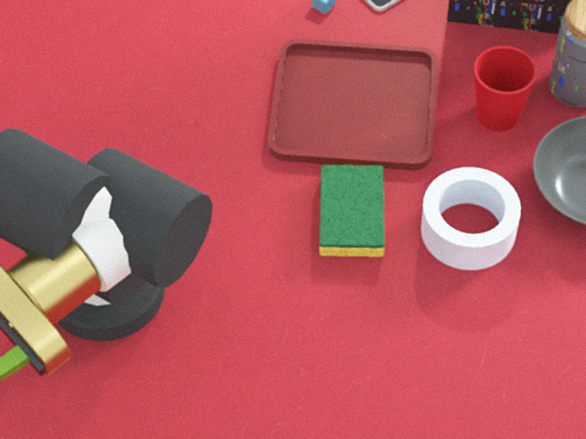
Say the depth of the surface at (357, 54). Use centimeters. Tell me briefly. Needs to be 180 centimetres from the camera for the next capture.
Roughly 183 centimetres from the viewpoint.
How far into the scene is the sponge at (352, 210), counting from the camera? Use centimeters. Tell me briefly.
Roughly 167 centimetres.
